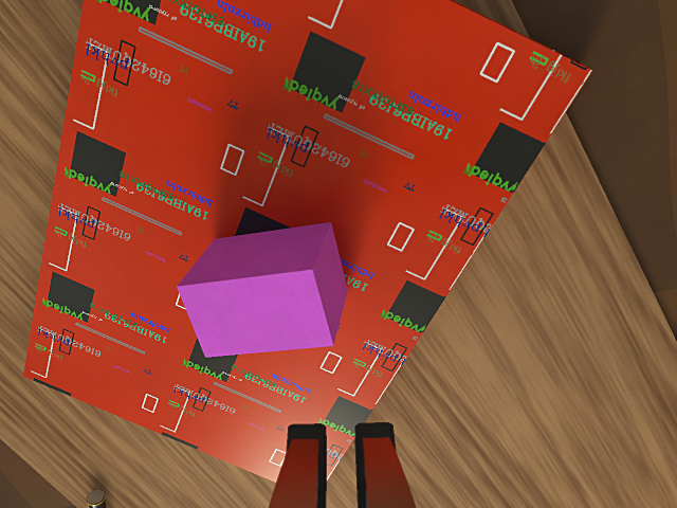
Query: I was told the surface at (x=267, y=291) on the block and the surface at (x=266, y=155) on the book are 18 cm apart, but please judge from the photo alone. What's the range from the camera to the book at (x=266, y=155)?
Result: 19.9 cm.
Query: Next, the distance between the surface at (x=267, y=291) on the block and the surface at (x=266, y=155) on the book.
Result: 5.2 cm.
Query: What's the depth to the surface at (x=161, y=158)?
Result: 20.6 cm.
